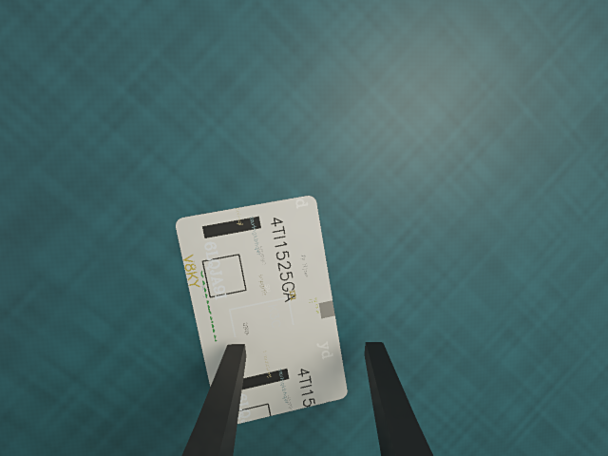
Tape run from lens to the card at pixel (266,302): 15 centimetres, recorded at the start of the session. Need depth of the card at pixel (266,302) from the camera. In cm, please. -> 15 centimetres
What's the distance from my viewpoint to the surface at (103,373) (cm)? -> 14.5 centimetres
